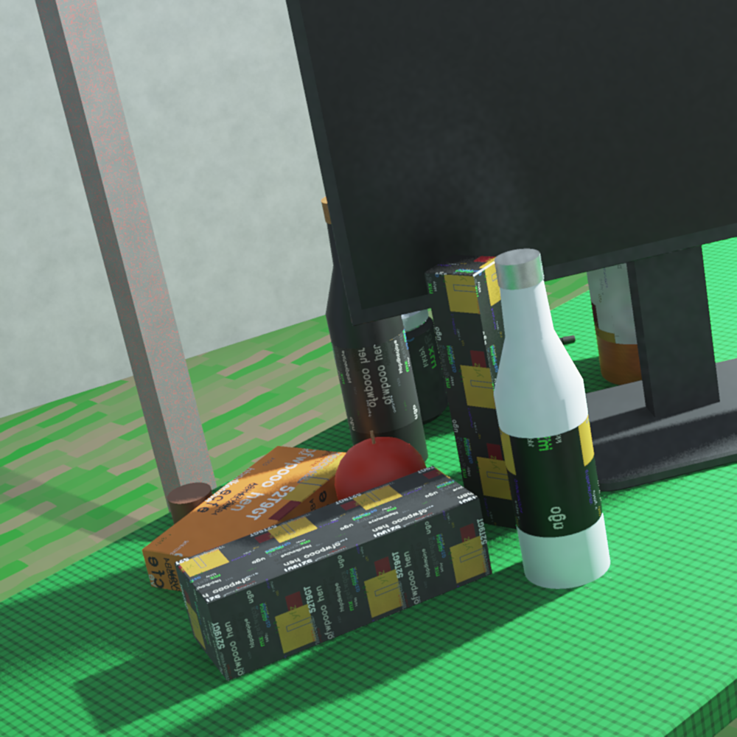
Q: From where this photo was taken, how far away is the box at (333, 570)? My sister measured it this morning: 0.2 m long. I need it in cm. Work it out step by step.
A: Real span ≈ 20.0 cm (as stated)
Edges: (191, 625), (481, 516)
Span in the image = √((481 − 191)² + (625 − 516)²) = 310 px
Focal length ≈ 1610 px
Distance = focal length × real span / span in the image = 1610 × 20.0 / 310 = 103.9 cm
